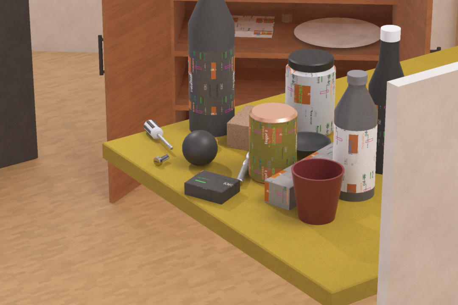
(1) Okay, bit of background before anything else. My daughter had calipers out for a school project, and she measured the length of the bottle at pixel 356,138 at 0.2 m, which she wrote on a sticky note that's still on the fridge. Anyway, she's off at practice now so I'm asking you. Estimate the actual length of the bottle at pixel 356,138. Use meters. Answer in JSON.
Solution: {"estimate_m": 0.2}
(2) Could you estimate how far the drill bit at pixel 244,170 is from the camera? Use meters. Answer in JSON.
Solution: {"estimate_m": 2.3}
